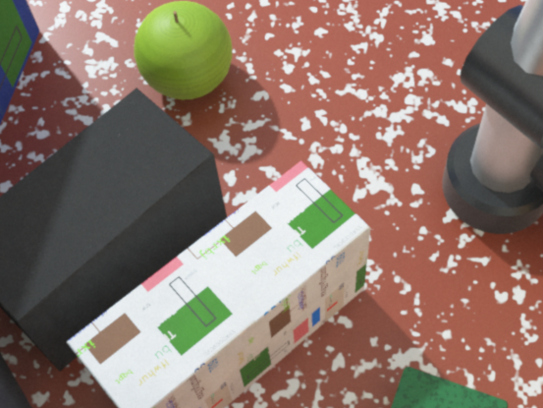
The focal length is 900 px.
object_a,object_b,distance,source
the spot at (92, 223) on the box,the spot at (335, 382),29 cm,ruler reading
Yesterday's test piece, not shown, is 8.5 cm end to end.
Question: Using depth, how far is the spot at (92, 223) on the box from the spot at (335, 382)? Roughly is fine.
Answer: You said it's 29 cm.

